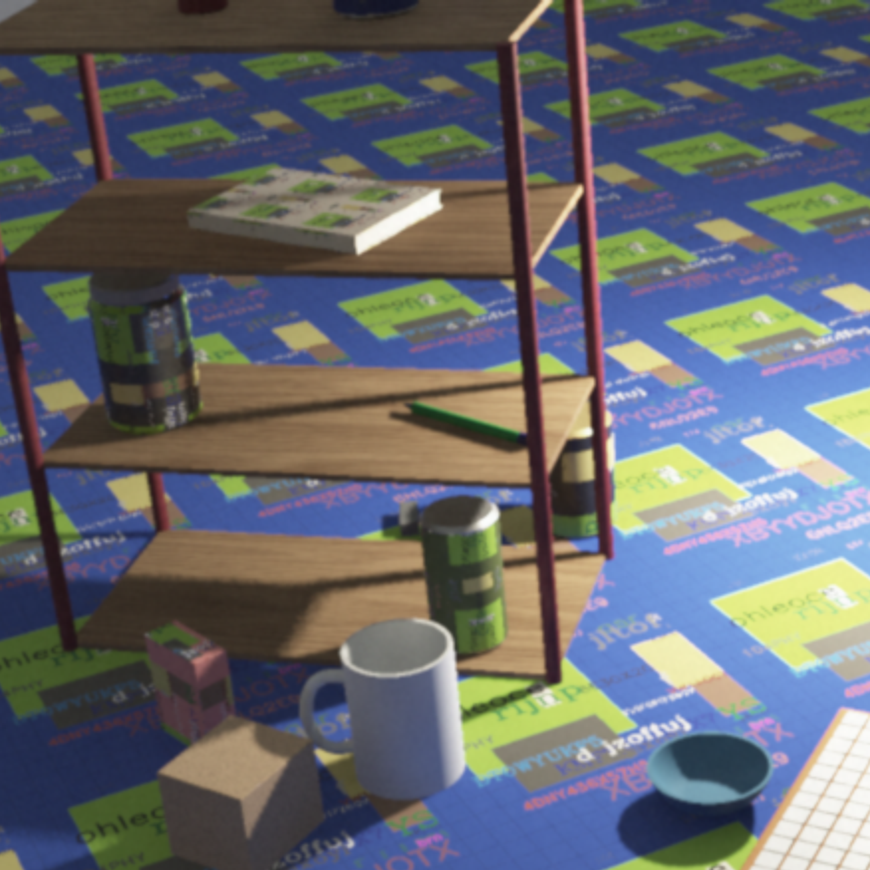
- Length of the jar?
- 0.14 meters
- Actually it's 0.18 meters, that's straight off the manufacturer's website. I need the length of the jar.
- 0.18 meters
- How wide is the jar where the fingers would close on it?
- 0.1 meters
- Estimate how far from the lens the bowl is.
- 2.1 meters
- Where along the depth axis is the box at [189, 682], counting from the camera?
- 2.17 meters
